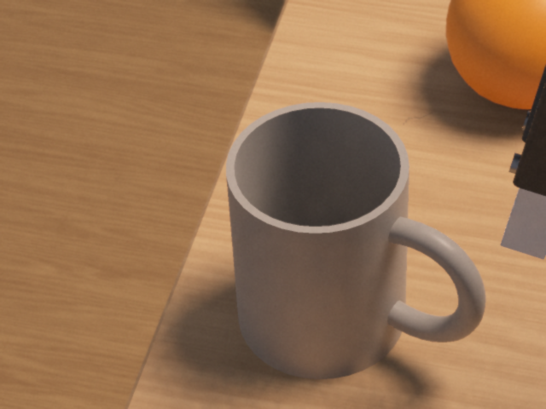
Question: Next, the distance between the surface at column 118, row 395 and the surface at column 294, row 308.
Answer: 1199 mm

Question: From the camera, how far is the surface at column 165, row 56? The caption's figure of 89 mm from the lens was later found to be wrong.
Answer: 2170 mm

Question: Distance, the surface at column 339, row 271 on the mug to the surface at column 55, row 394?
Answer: 1235 mm

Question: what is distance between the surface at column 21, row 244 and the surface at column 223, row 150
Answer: 264 mm

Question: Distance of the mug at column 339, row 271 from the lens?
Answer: 620 mm

